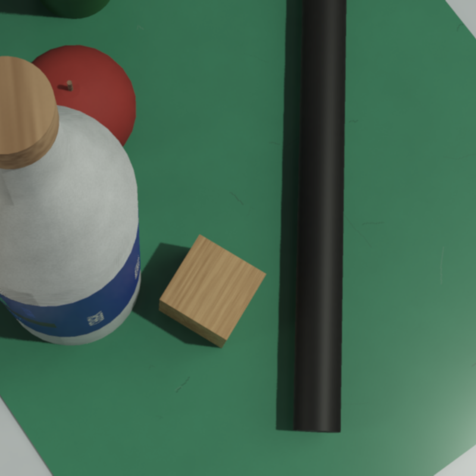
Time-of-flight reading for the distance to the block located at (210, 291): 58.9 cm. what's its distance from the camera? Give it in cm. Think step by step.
Distance ≈ 58.9 cm (your figure)
Answer: 58.9 cm
